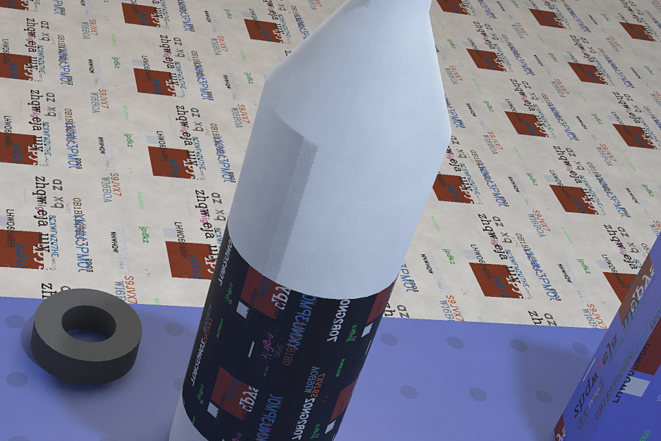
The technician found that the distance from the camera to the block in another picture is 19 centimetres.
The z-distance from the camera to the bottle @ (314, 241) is 52.9 centimetres.
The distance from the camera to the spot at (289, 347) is 56.4 centimetres.
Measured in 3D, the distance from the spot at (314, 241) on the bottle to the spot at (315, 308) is 3.8 centimetres.
